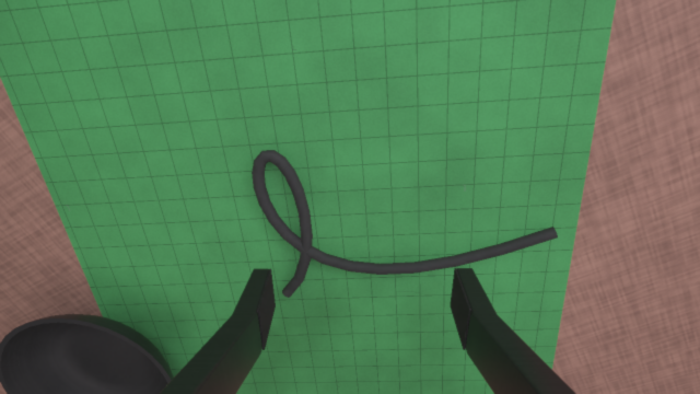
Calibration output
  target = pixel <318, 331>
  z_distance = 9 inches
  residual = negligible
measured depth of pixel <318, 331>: 9 inches
